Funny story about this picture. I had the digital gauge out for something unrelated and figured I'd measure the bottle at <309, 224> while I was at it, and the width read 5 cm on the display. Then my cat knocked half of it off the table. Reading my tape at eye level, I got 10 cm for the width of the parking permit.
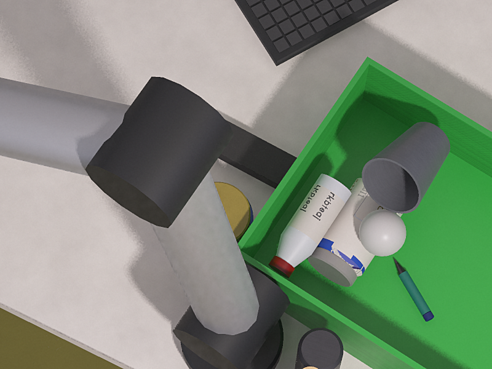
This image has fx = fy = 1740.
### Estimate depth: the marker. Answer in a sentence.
Seen from the camera, the marker lies at a depth of 245 cm.

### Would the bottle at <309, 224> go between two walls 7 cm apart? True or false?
True.

